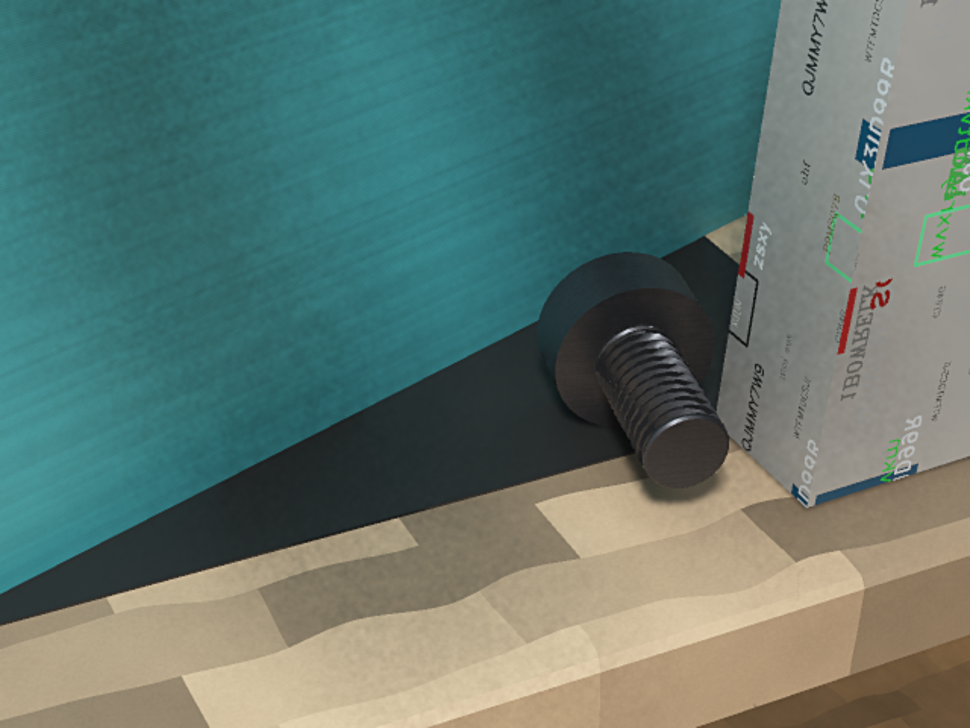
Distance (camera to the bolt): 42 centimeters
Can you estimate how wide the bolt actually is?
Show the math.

Depth = 42.0 cm (as stated)
Edge pixels: (571, 408), (713, 337)
Size in the image = √((713 - 571)² + (408 - 337)²) = 159 px
Focal length ≈ 1830 px
True size = depth · size in the image / focal length = 42.0 · 159 / 1830 = 3.6 cm
